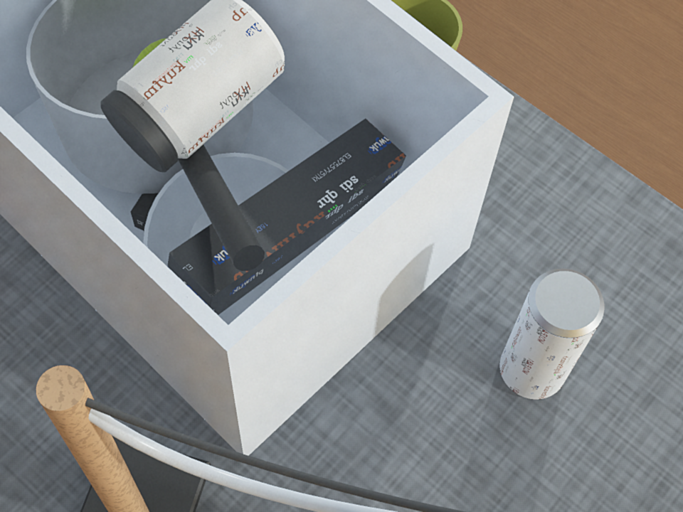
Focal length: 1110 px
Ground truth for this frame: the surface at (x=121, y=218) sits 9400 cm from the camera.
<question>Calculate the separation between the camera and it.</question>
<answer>9400 cm can't be right. It looks like about 93.7 cm.</answer>
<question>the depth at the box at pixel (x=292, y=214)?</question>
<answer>80.5 cm</answer>
